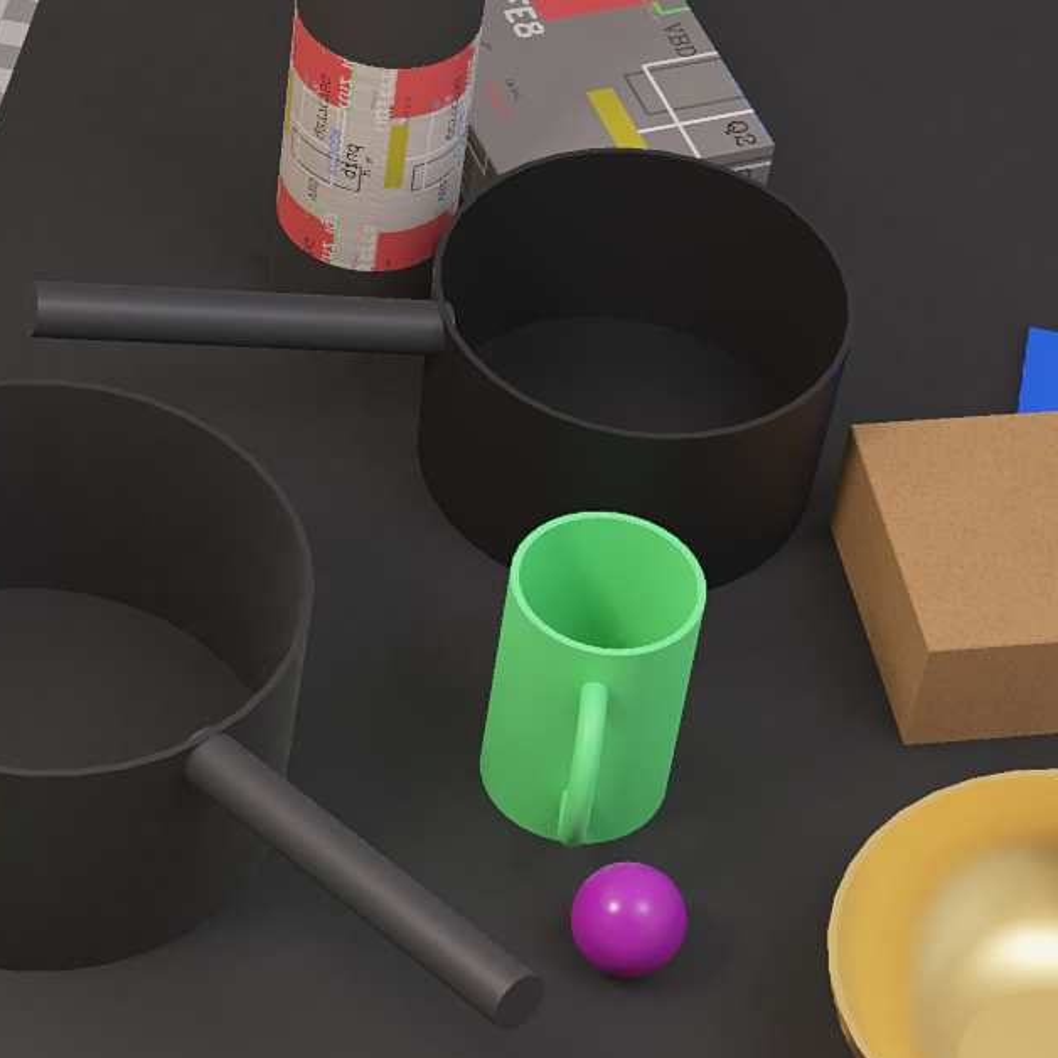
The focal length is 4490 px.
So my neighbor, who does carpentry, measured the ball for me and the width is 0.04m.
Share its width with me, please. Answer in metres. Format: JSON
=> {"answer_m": 0.04}
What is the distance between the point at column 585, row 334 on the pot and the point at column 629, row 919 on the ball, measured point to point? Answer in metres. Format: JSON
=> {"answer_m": 0.34}
